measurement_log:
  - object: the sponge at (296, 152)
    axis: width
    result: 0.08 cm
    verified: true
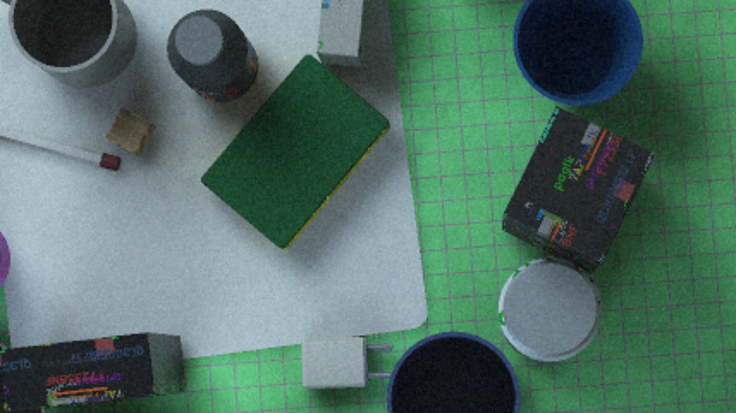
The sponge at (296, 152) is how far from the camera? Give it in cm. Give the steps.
0.08 cm can't be right, so I'll go by the picture.
Physical size ≈ 7.5 cm
Edge pixels: (253, 115), (338, 188)
Size in the image = √((338 − 253)² + (188 − 115)²) = 112 px
Focal length ≈ 2910 px
Depth = focal length × physical size ÷ size in the image = 2910 × 7.5 ÷ 112 = 194.9 cm
